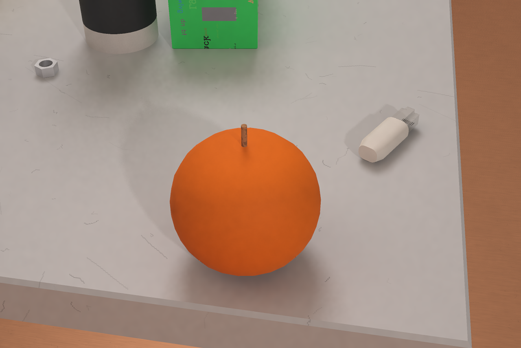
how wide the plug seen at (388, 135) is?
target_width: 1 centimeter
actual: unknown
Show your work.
Distance from the camera ≈ 40.0 cm
Edges: (379, 124), (397, 144)
Size in pixels = √((397 − 379)² + (144 − 124)²) = 27 px
Focal length ≈ 720 px
True size = distance from the camera × size in pixels / focal length = 40.0 × 27 / 720 = 1.5 cm
